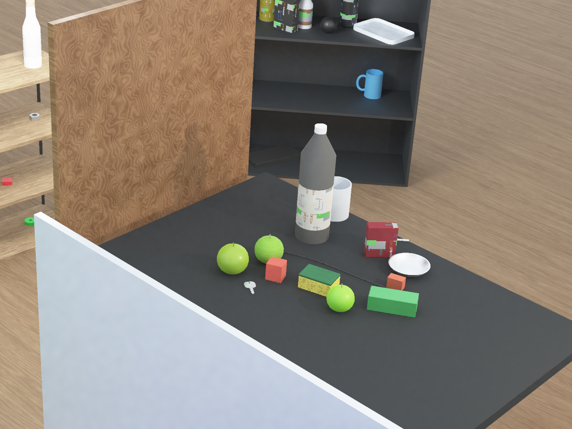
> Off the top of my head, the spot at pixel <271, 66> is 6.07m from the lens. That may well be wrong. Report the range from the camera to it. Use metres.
5m
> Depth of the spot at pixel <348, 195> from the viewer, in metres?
3.16m
